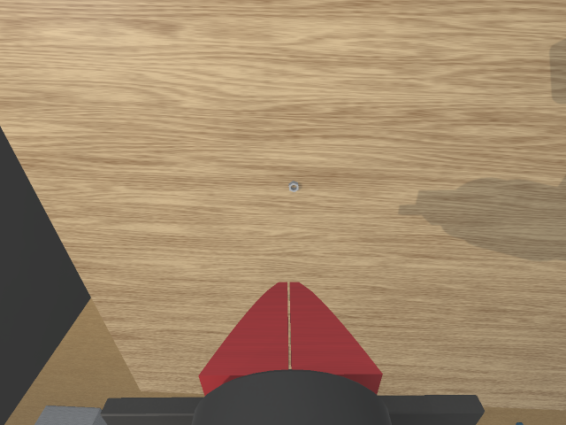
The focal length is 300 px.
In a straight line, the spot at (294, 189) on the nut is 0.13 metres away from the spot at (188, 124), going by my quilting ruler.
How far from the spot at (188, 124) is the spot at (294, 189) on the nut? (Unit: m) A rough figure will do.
0.13
